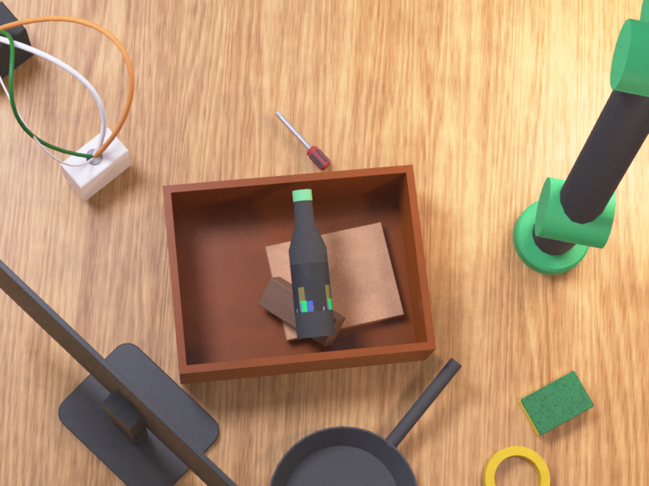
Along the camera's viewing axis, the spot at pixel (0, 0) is 2.55 m out.
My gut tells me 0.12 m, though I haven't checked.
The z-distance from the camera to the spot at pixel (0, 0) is 2.55 m.
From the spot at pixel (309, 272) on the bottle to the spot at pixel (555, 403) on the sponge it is 0.46 m.
